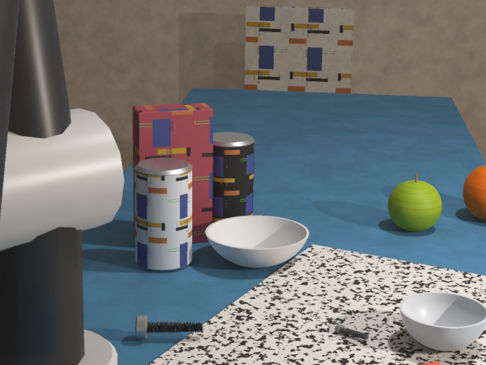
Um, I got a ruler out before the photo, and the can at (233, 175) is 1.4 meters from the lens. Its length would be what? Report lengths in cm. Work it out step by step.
Distance from the camera = 140.0 cm (given)
Opposite edges: (232, 216), (233, 132)
Apparent size = √((233 − 232)² + (216 − 132)²) = 84 px
Focal length ≈ 990 px
Actual size = distance from the camera × apparent size / focal length = 140.0 × 84 / 990 = 11.9 cm
